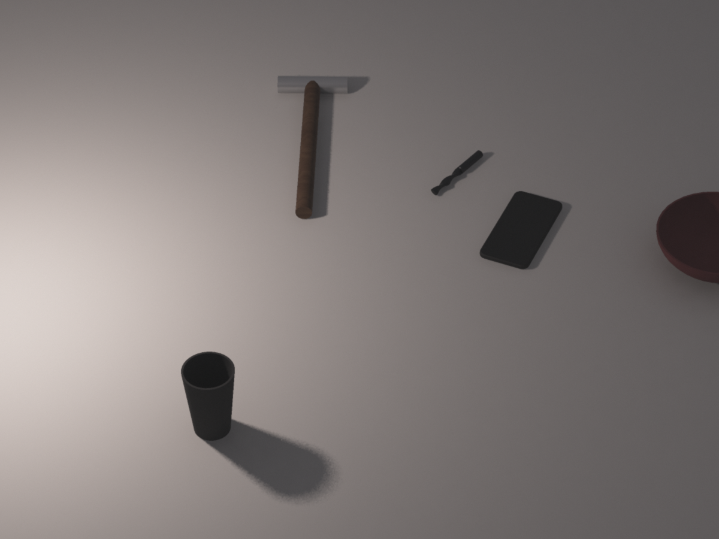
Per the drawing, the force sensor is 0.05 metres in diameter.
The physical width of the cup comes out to 0.06 metres.
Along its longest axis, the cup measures 0.12 metres.
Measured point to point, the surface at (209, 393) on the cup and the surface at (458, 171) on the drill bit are 0.66 metres apart.
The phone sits 3.31 metres from the camera.
